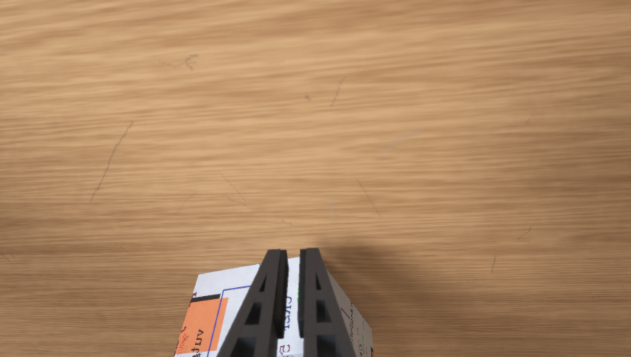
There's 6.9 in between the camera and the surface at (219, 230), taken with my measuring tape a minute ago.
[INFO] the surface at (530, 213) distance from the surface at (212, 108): 6.1 in
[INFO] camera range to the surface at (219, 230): 6.9 in
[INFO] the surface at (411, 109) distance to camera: 4.5 in
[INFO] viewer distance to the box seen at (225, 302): 7.4 in
